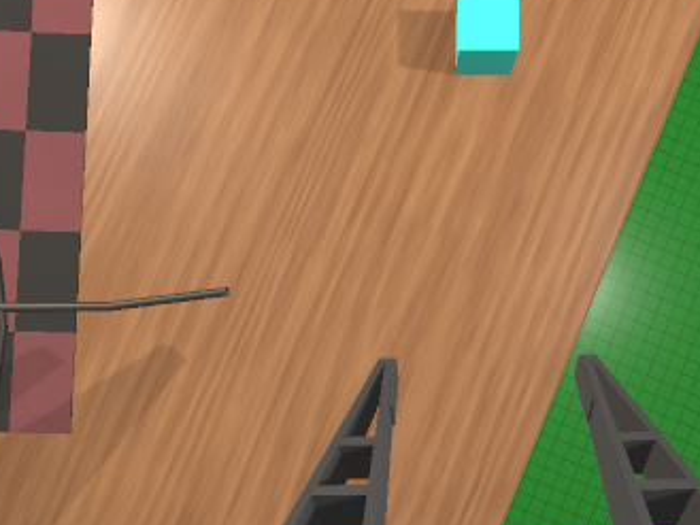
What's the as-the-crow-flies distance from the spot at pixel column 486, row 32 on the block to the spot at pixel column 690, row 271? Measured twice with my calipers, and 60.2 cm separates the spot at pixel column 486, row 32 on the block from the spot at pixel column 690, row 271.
60.2 cm
